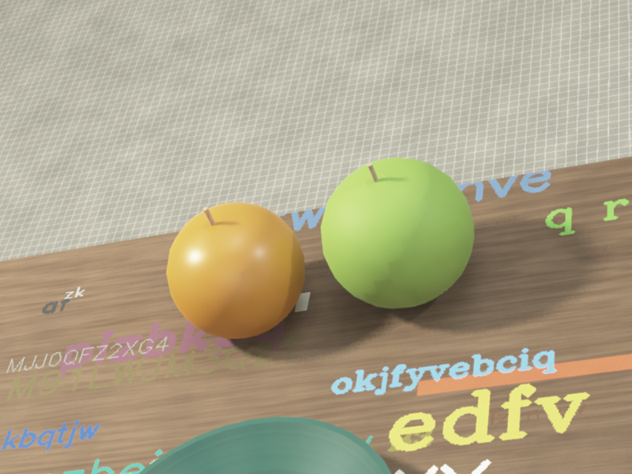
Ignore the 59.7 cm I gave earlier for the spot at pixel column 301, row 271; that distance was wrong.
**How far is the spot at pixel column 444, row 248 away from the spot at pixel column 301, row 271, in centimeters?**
7.9

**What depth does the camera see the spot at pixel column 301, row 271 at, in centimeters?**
77.3

